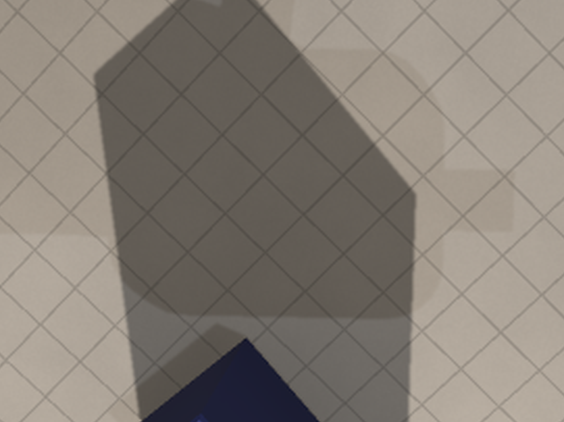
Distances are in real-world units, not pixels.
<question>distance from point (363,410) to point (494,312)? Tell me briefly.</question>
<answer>41 millimetres or so.</answer>
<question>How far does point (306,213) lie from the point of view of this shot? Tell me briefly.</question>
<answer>298 millimetres.</answer>
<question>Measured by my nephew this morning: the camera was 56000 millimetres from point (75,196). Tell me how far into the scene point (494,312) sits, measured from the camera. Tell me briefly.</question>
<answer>The depth is 296 millimetres.</answer>
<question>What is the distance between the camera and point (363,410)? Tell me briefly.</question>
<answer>I'd estimate 305 millimetres.</answer>
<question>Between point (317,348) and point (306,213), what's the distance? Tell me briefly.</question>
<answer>I'd say 34 millimetres.</answer>
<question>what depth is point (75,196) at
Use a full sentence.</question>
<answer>It looks closer to 305 millimetres, so I'd double-check that 56000 millimetres.</answer>
